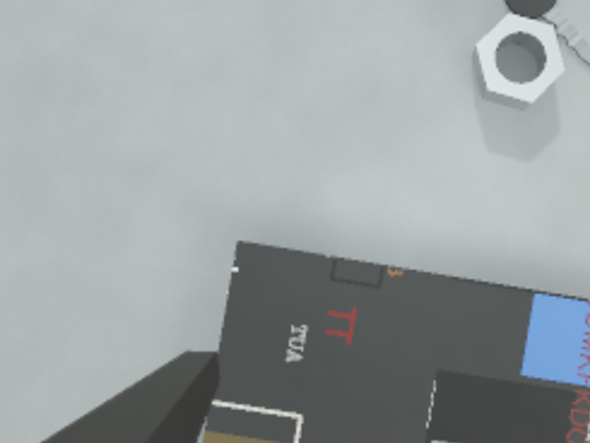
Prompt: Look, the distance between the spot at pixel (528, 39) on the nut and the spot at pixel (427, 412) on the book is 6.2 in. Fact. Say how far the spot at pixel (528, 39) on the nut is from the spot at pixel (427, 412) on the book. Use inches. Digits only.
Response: 6.2

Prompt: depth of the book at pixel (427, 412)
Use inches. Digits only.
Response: 10.3

